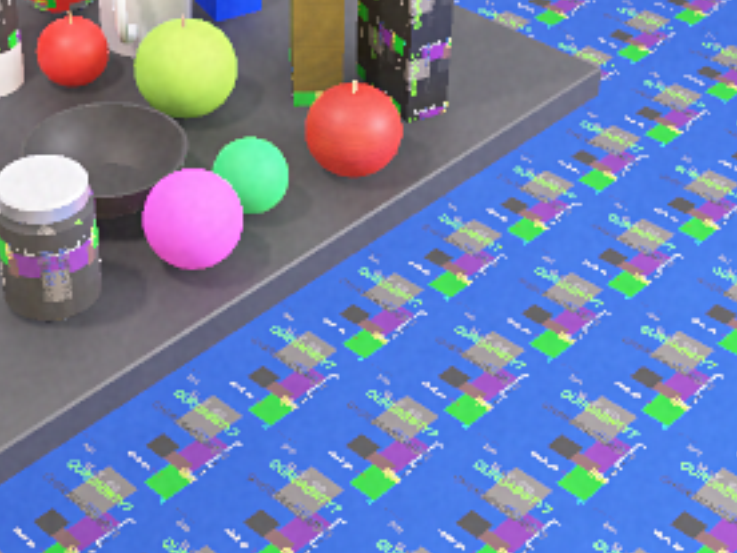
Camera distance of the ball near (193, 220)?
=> 105.4 cm.
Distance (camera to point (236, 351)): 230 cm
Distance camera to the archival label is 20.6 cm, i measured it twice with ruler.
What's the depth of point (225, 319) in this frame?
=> The camera is 109.5 cm from point (225, 319).
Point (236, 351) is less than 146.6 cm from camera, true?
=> no
